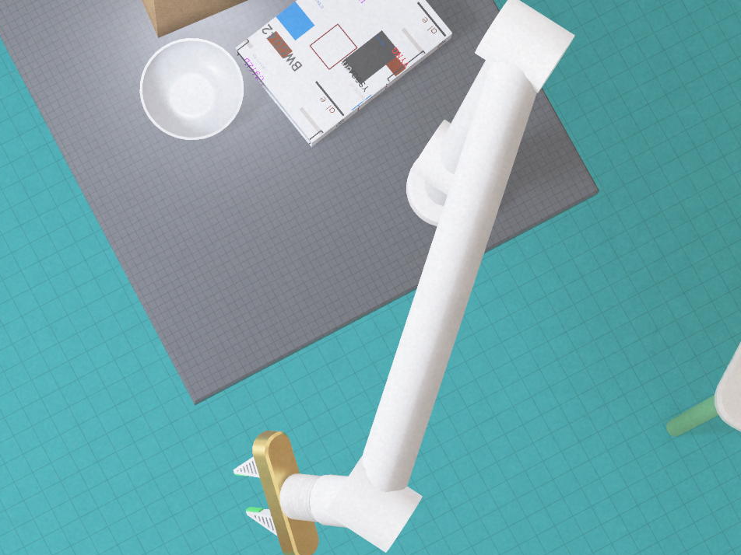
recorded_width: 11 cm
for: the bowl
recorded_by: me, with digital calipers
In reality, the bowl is 11 cm wide.
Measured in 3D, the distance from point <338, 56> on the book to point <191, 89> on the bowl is 16 cm.
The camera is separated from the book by 287 cm.
